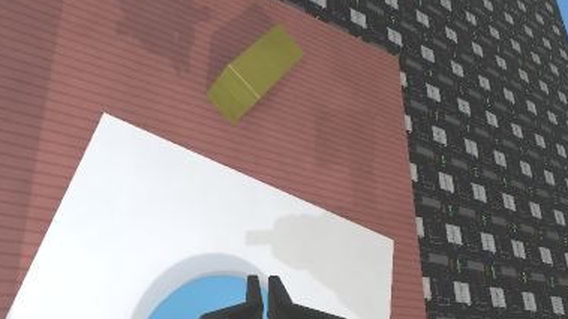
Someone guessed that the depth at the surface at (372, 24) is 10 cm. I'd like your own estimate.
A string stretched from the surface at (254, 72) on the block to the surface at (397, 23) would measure 258 cm.
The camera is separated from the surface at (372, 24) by 248 cm.
